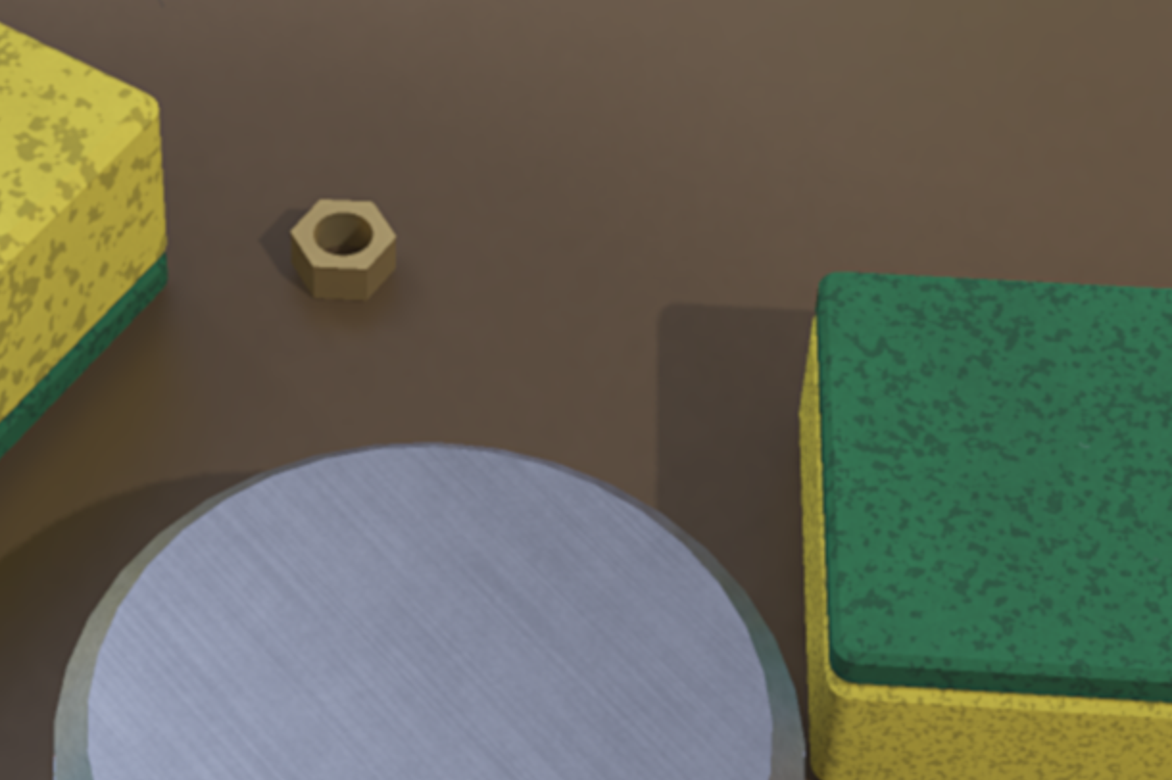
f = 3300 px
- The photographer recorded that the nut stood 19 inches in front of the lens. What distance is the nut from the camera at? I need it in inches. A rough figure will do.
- 19 inches
